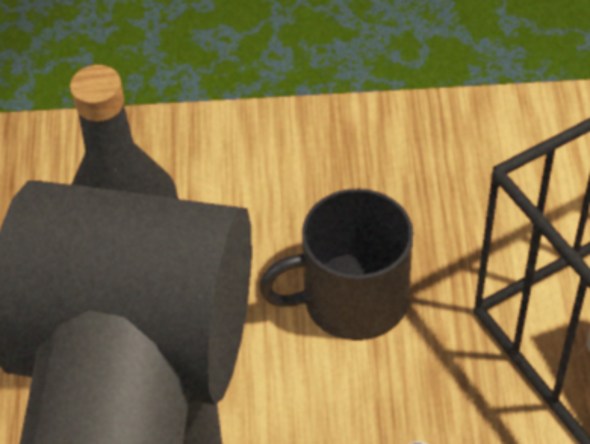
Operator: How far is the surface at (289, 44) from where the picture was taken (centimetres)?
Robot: 244
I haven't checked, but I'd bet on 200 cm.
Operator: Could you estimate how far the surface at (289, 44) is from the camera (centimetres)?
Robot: 244
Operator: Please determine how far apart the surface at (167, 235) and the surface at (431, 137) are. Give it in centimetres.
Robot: 60
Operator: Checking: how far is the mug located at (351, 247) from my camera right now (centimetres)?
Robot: 111
